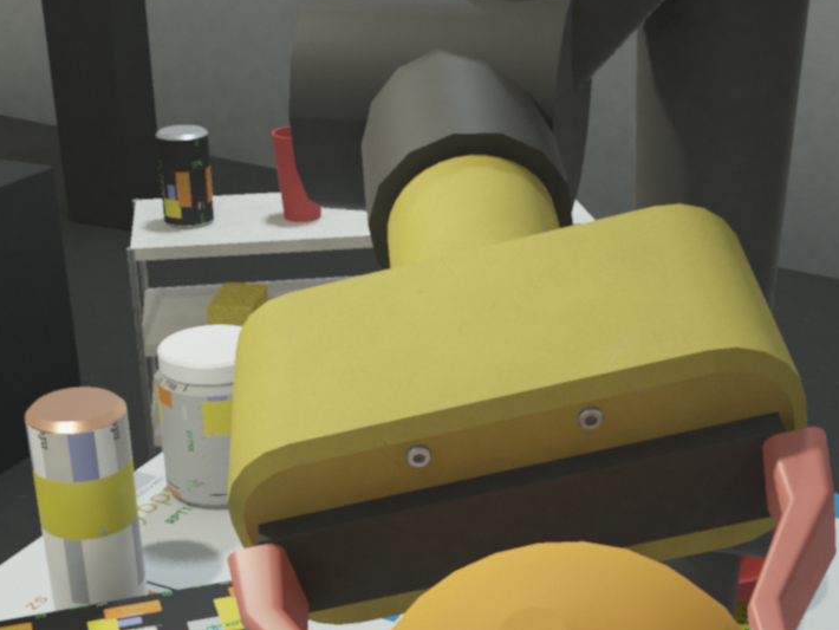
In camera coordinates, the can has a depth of 71.1cm.
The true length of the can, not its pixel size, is 11.8cm.
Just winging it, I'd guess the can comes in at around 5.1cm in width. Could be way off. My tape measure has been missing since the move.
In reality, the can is 5.2cm wide.
